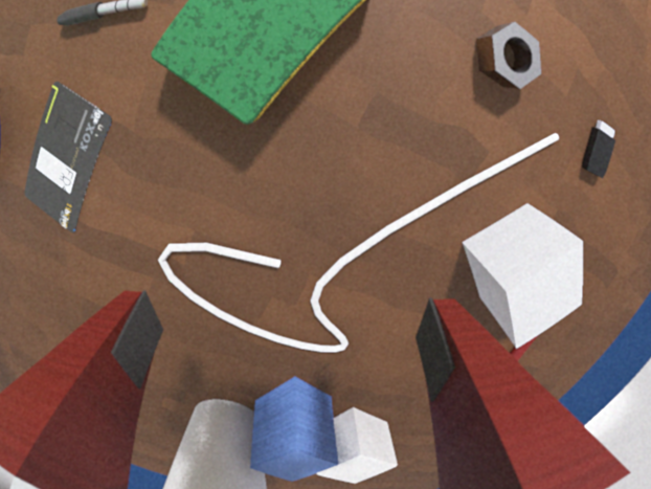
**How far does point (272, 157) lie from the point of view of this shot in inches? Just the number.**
6.1

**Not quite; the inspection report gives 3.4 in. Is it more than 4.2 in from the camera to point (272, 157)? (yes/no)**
no

